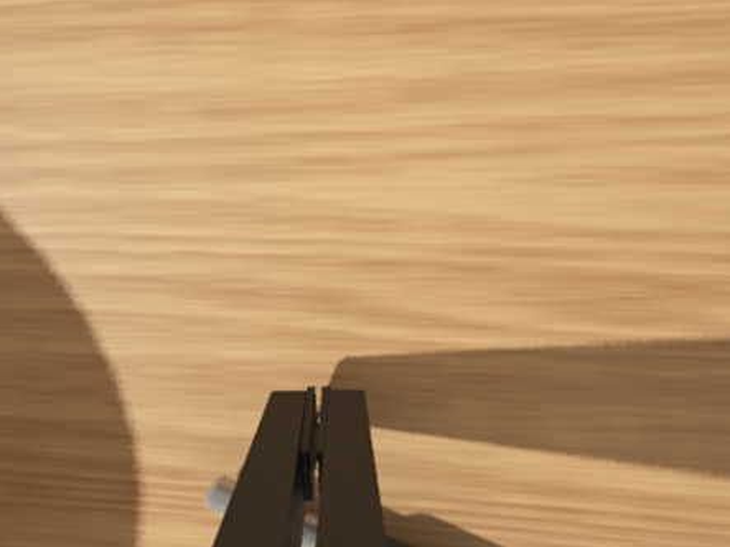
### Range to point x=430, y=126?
106mm

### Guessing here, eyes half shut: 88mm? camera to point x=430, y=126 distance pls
106mm

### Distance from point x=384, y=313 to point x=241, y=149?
36mm

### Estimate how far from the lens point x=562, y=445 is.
117mm

